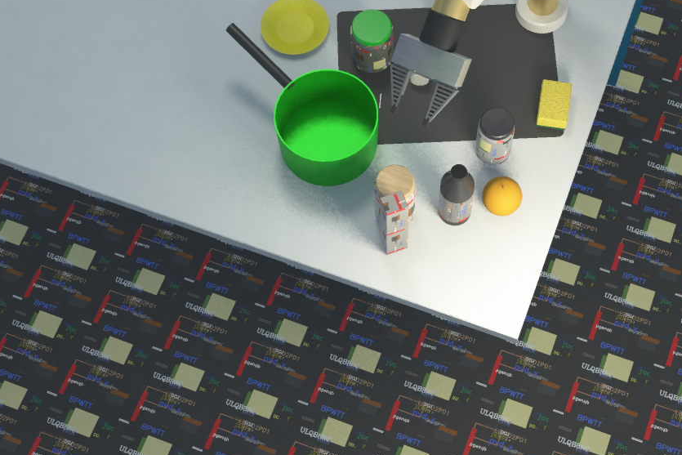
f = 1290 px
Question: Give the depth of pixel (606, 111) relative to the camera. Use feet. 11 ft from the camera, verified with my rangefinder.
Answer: 11

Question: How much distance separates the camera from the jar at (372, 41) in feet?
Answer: 8

